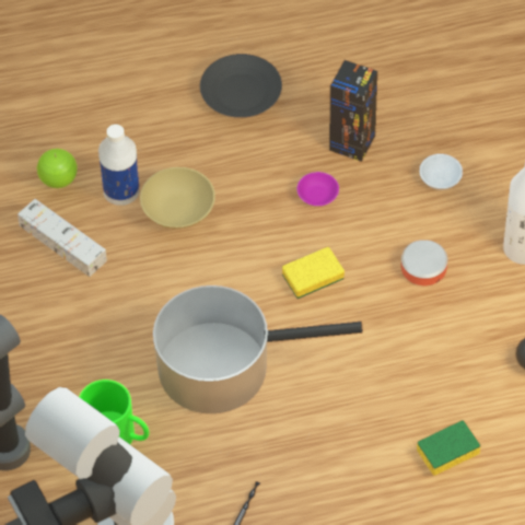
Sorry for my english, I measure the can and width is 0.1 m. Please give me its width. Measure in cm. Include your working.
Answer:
Physical span: about 10.0 cm (as stated)
So the width is 10.0 cm.
